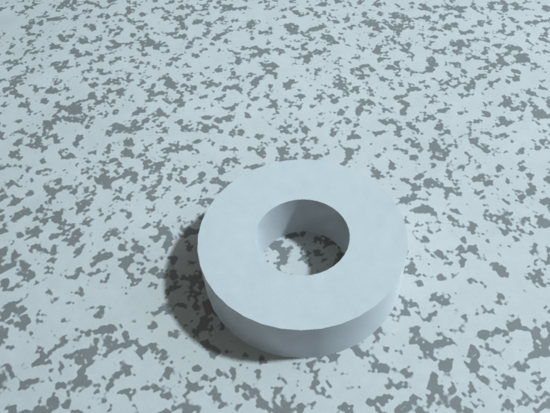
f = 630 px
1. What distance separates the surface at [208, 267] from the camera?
I'd estimate 8.1 inches.
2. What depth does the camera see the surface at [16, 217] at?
Around 9.8 inches.
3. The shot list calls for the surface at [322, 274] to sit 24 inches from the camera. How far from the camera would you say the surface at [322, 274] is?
Approximately 8 inches.
